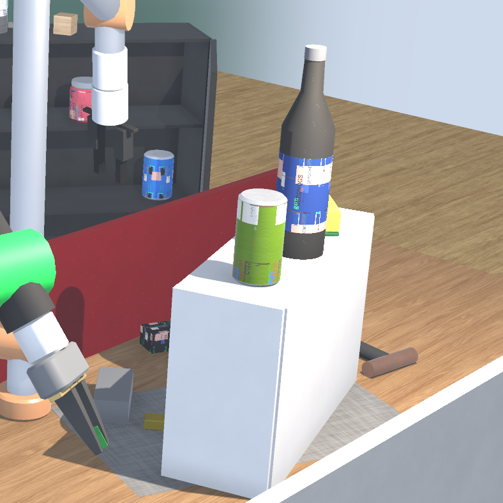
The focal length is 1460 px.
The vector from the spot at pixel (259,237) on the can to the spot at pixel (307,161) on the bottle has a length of 16 cm.
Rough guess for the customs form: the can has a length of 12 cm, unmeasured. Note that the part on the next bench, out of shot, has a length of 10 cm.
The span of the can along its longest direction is 13 cm.
